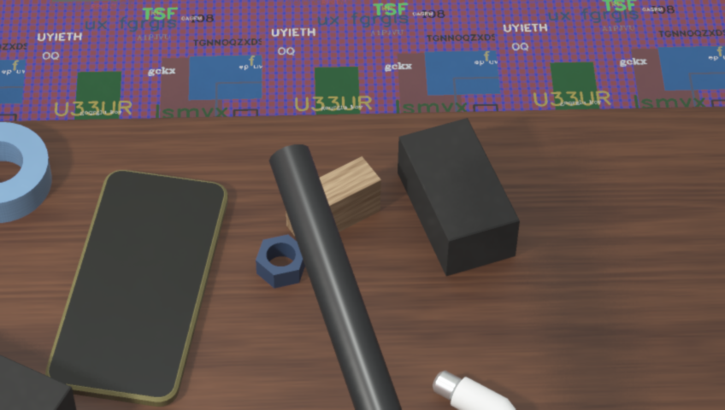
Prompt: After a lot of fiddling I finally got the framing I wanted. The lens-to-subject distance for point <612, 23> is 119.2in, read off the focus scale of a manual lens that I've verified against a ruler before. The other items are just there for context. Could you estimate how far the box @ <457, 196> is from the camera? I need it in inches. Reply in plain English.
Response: It's 55.7in away.

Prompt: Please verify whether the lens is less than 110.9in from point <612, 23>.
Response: no

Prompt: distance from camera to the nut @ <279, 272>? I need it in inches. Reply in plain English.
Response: The depth is 55.5in.

